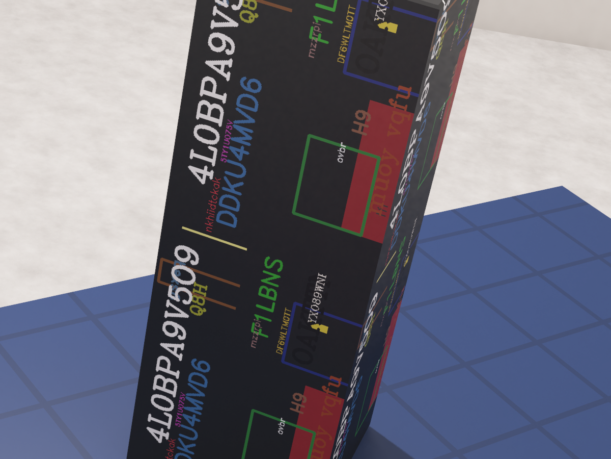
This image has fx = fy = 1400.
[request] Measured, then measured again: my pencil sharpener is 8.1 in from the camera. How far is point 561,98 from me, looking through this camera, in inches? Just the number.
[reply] 118.5
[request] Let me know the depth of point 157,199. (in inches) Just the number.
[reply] 90.8
